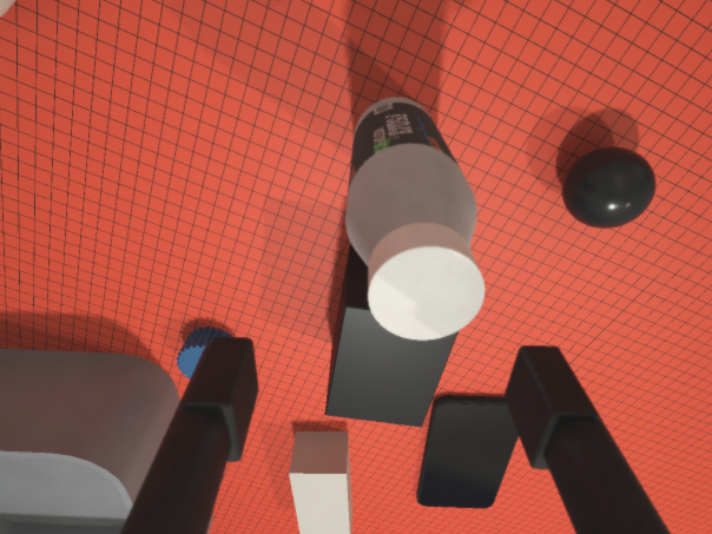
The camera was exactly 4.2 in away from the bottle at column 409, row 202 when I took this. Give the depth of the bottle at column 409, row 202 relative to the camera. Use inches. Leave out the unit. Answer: 4.2
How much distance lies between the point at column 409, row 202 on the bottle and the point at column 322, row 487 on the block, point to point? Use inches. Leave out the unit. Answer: 10.9
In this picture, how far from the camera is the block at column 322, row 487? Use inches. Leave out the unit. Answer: 12.3
